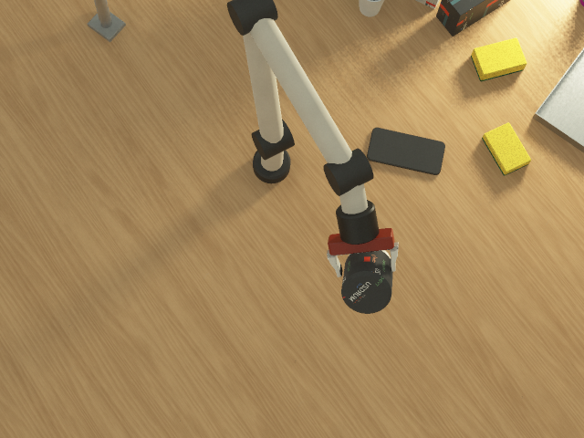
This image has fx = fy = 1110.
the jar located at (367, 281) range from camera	1.96 m
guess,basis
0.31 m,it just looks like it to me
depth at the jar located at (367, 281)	1.96 m
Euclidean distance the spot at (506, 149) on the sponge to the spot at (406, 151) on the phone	0.21 m
